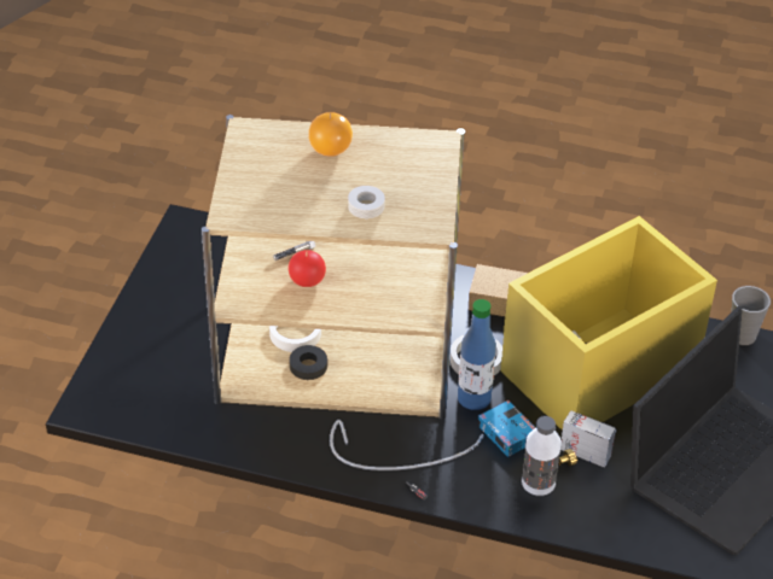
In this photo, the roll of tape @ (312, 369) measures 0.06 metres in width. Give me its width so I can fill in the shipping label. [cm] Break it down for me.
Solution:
True span = 6.0 cm, as given
There's nothing to calculate: the width is 6.0 cm.
